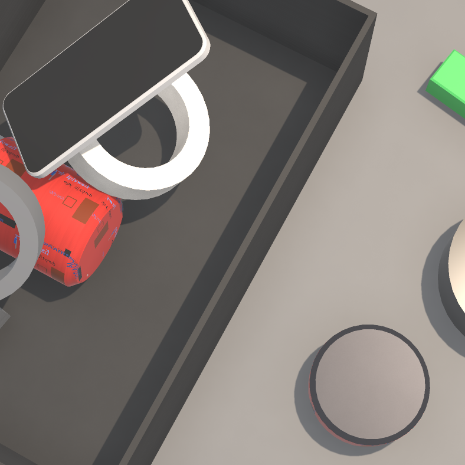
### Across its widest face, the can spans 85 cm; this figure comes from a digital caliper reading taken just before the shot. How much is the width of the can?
About 85 mm, going by the photo. Is 85 cm a typo?

